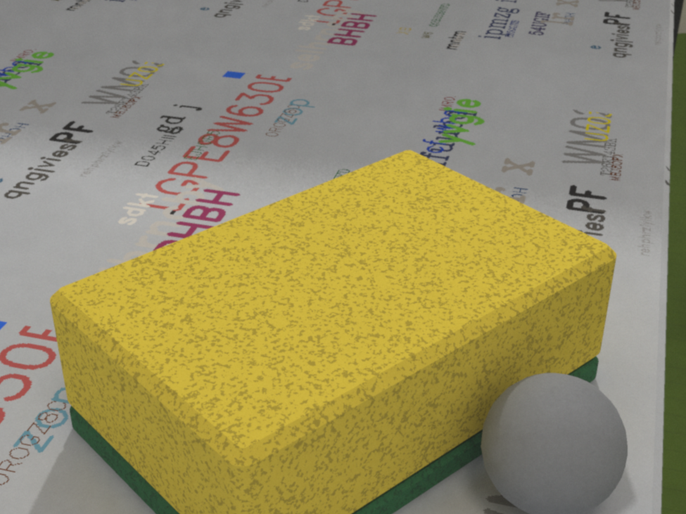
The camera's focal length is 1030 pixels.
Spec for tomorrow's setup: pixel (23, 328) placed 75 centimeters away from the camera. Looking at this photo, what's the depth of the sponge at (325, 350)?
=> 18.1 centimeters
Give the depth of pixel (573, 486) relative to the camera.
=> 17.9 centimeters
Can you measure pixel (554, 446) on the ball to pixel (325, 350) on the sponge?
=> 4.3 centimeters
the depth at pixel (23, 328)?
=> 24.5 centimeters
